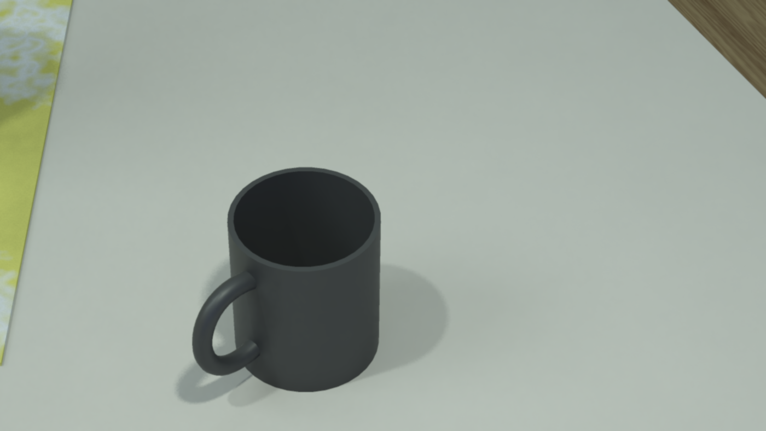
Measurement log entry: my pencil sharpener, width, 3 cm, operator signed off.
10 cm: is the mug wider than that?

Nope

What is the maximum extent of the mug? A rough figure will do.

11 cm

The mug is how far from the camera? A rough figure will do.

82 cm

